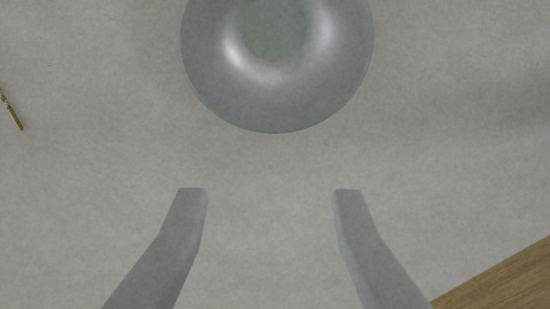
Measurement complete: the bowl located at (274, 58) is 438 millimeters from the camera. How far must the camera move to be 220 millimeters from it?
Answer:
218 millimeters
